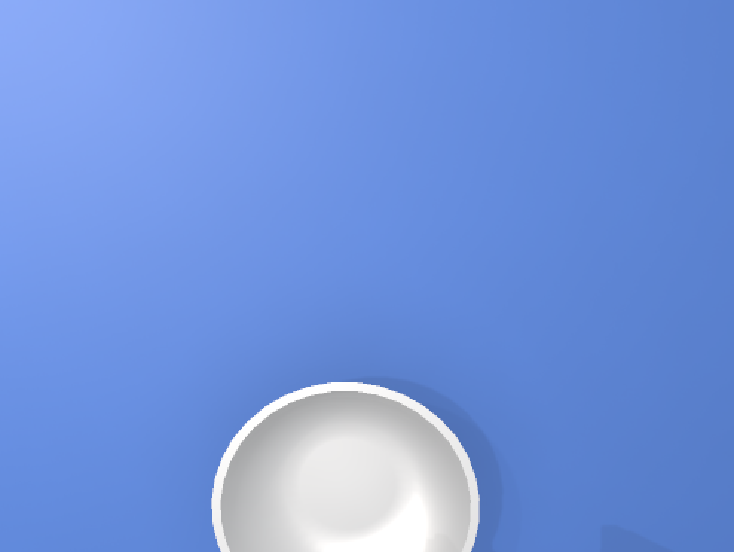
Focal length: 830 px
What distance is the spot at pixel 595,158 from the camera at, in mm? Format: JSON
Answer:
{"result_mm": 282}
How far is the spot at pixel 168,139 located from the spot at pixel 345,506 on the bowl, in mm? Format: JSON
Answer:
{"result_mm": 145}
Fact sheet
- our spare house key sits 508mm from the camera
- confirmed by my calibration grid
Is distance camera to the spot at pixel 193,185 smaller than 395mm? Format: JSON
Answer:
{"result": true}
